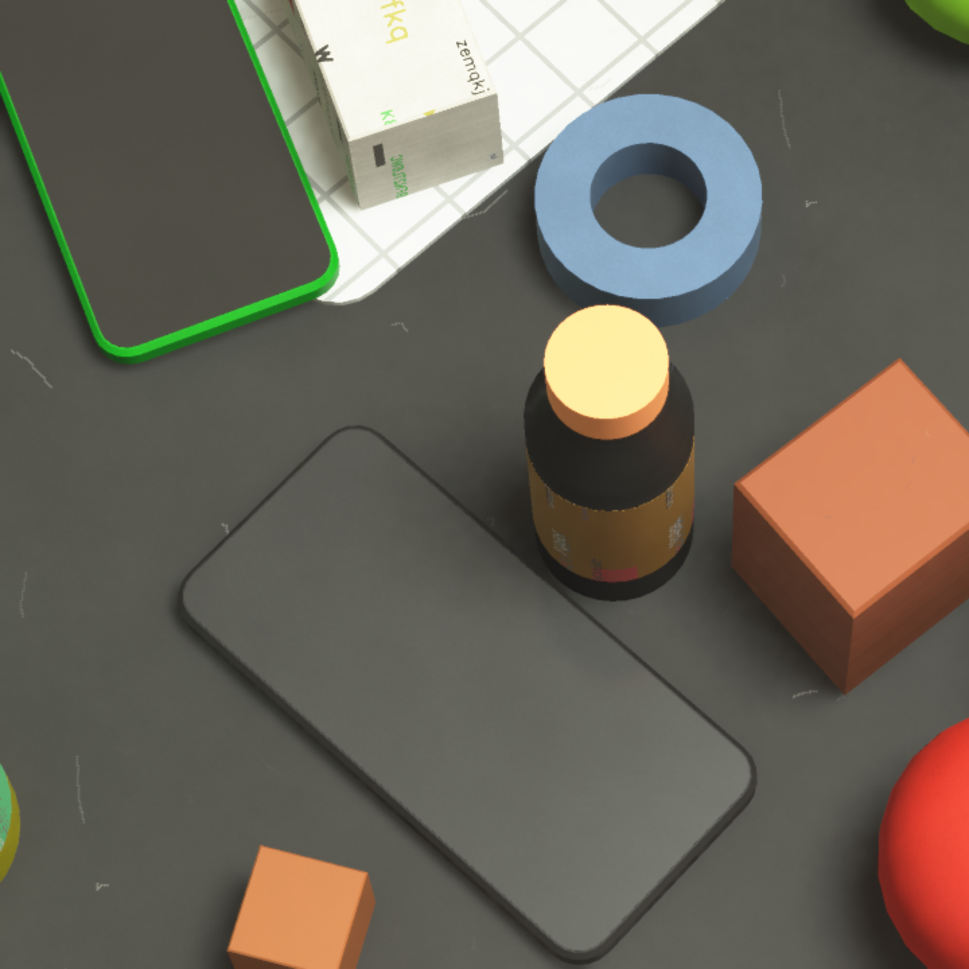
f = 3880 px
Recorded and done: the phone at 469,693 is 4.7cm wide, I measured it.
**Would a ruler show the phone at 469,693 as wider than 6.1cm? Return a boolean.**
false

